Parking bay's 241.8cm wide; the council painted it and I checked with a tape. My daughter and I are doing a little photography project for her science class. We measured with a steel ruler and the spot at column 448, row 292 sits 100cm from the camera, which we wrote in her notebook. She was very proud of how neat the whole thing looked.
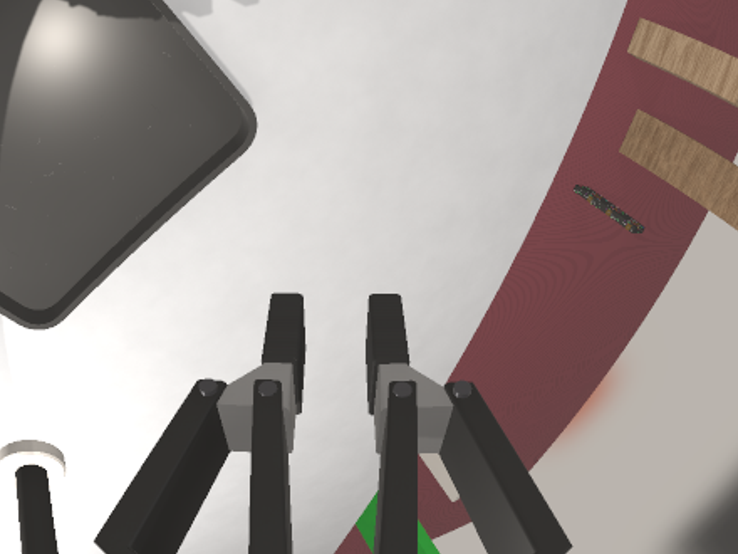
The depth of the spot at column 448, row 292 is 100cm.
